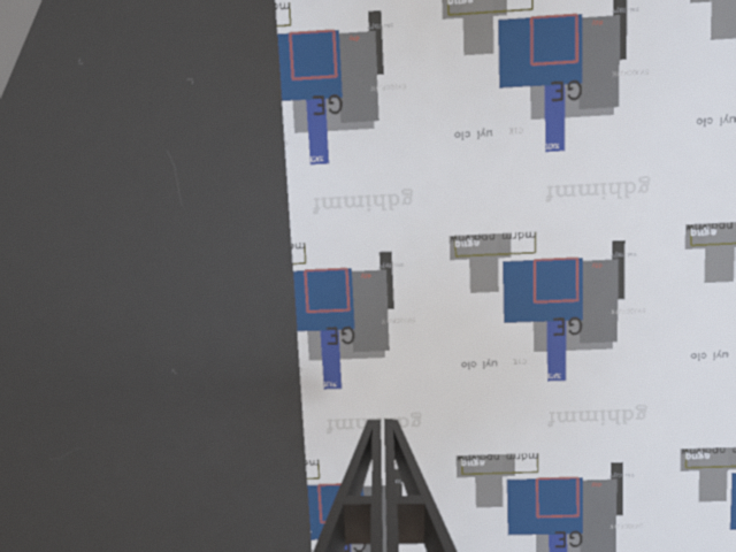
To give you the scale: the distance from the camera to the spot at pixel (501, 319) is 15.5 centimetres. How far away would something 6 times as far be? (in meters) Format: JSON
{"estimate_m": 0.93}

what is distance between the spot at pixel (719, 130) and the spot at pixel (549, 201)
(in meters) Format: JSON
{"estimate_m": 0.053}

